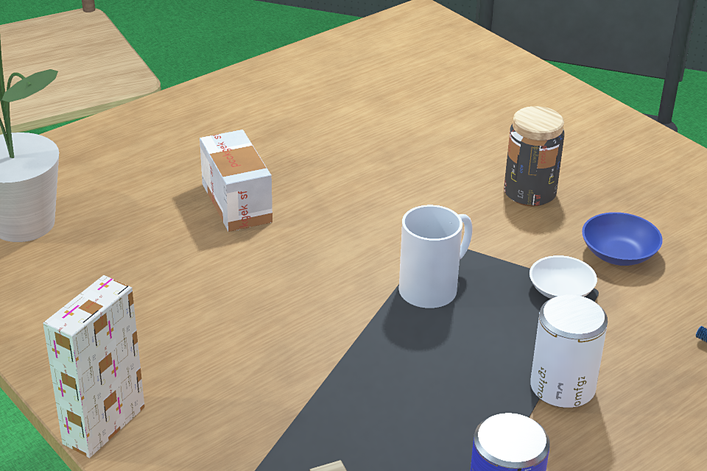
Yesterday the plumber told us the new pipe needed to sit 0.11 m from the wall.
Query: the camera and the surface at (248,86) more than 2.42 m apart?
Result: no
